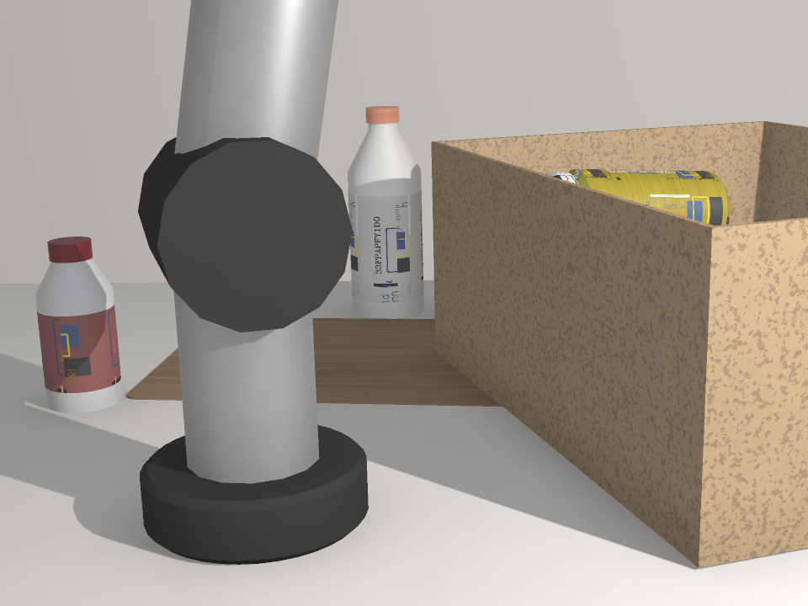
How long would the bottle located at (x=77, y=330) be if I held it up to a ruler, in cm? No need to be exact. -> ~12 cm.
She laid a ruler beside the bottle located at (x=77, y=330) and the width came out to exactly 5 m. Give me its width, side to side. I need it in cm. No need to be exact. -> About 5 cm, going by the photo. Is 5 m a typo?
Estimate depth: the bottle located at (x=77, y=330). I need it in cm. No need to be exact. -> ~80 cm.
